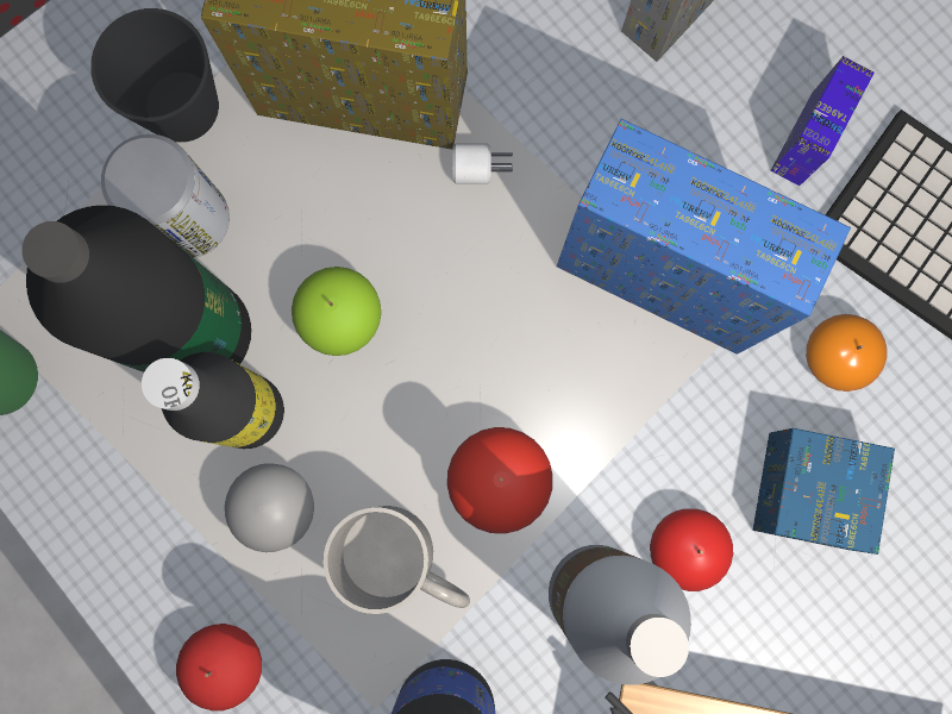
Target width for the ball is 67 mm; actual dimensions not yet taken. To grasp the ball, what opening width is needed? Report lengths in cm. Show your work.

Depth ≈ 83.3 cm
Endpoints: (225, 507), (313, 507)
Size in the image = 313 - 225 = 88 px
Focal length ≈ 1130 px
Real size = depth · size in the image / focal length = 83.3 · 88 / 1130 = 6.5 cm
